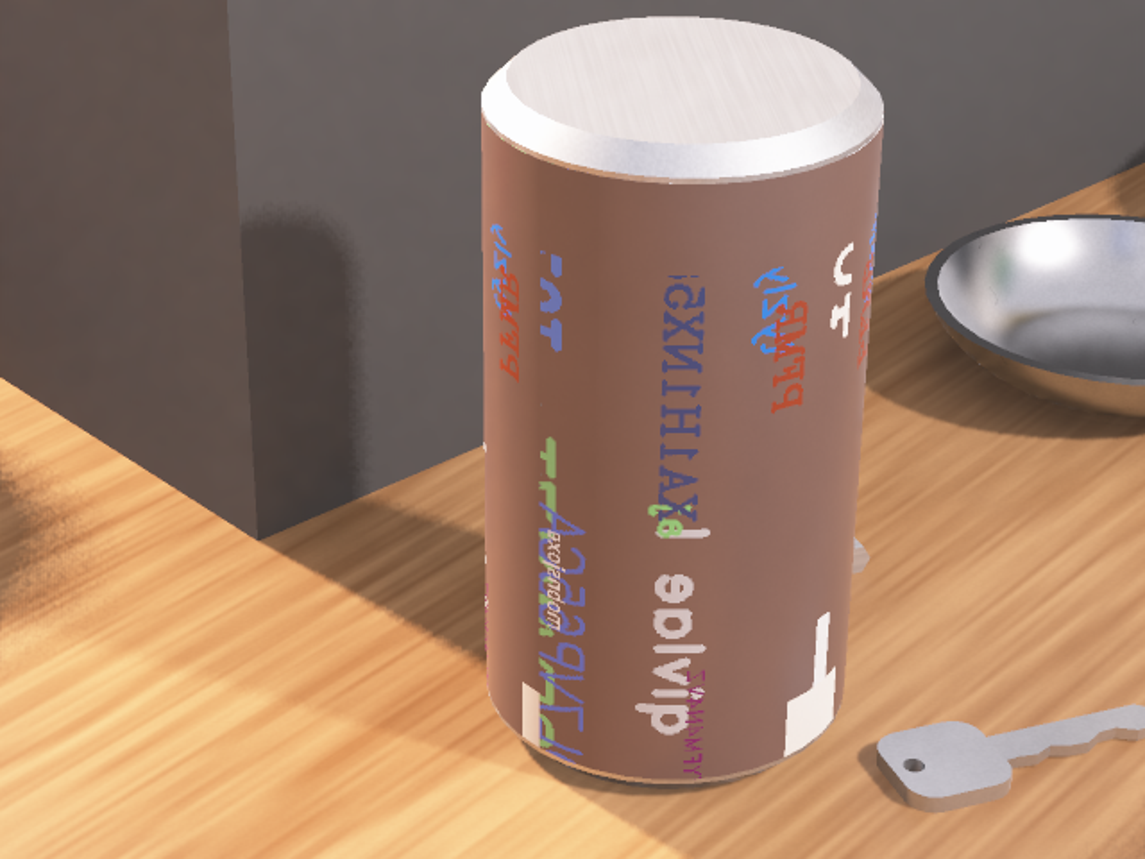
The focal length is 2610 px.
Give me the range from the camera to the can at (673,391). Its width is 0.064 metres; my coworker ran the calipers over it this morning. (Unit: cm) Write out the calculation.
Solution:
Actual span ≈ 6.4 cm (your figure)
Edge pixels: (485, 402), (863, 402)
Span in pixels = 863 - 485 = 378 px
Distance from the camera = focal length * actual span / span in pixels = 2610 * 6.4 / 378 = 44.2 cm
